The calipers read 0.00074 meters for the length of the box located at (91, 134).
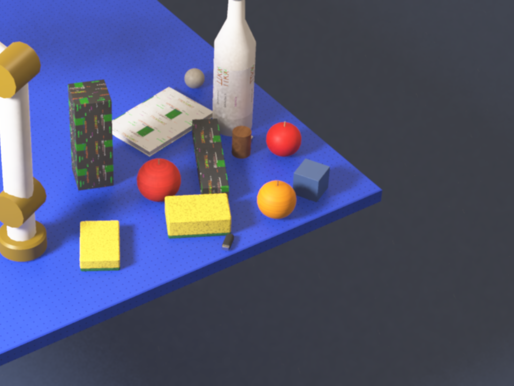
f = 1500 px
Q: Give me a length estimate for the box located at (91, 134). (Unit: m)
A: Roughly 0.2 meters. The 0.00074 meters figure must have the wrong number or unit.
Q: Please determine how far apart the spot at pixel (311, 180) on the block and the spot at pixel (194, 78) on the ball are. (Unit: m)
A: 0.39 meters
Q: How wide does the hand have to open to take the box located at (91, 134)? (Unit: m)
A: 0.07 meters
